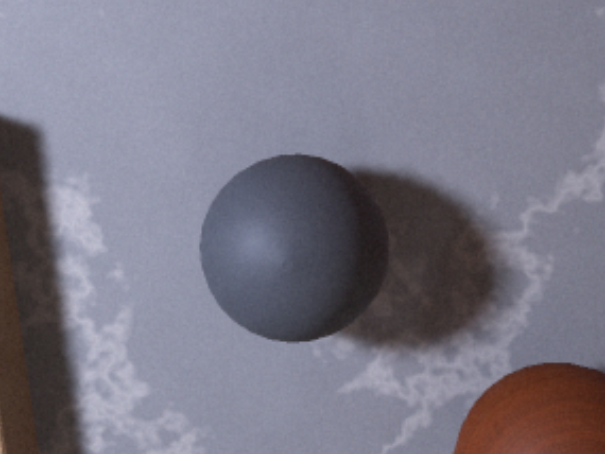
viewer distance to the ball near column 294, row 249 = 238 mm
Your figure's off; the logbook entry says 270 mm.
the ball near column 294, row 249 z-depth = 270 mm
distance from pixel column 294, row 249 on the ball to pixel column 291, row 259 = 3 mm
